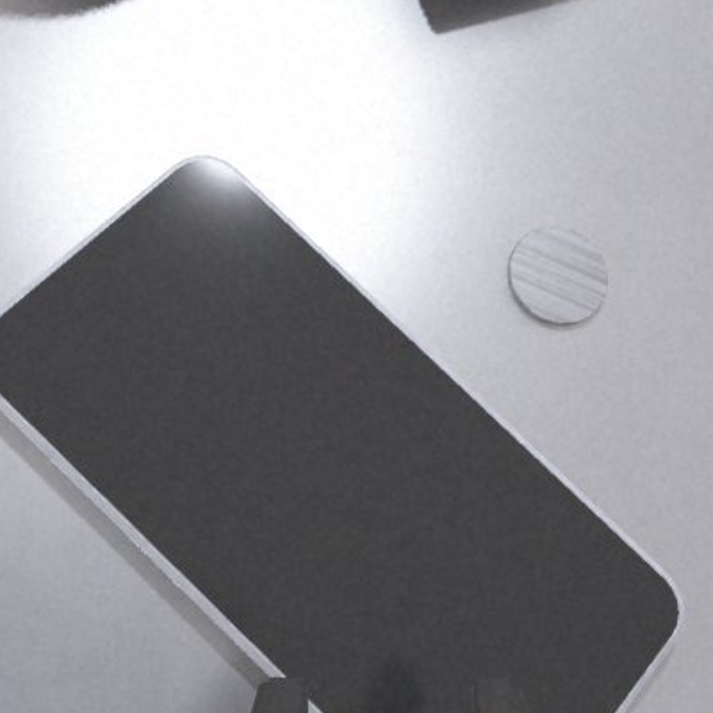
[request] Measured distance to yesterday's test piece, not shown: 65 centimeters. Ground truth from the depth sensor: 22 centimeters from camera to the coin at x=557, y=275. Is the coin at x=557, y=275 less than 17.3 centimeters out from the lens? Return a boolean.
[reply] false
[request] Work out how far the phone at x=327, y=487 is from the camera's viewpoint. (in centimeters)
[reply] around 19.2 centimeters
